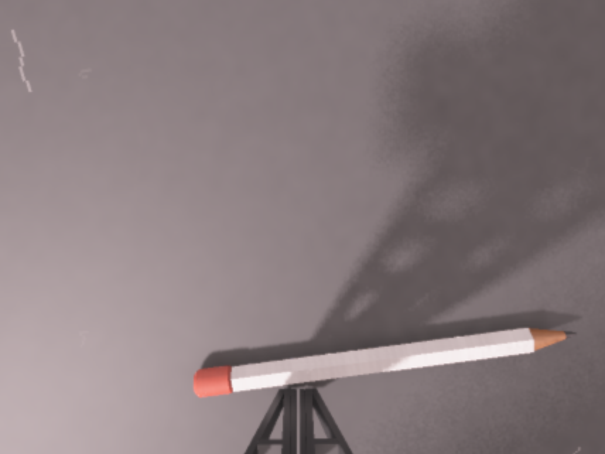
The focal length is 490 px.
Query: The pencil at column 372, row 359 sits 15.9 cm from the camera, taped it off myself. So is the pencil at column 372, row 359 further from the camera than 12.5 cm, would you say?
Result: yes
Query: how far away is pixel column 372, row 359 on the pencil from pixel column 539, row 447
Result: around 7.8 cm
